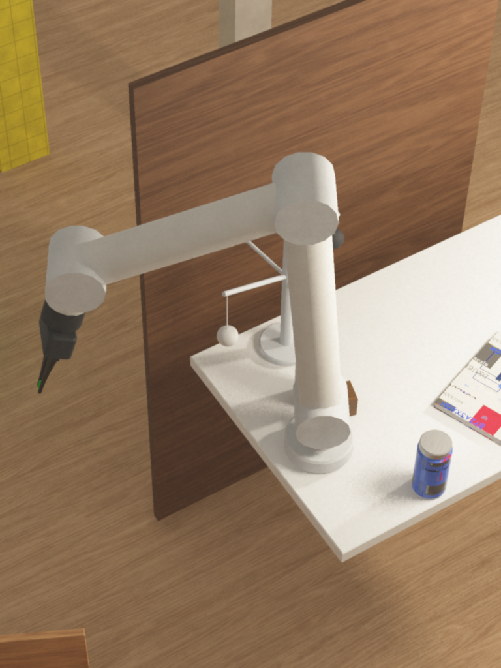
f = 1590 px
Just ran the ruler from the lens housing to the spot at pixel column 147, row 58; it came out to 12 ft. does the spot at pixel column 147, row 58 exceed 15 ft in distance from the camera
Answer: No.
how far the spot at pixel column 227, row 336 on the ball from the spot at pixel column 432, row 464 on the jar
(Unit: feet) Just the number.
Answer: 1
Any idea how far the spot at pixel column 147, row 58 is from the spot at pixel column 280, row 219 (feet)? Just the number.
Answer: 6
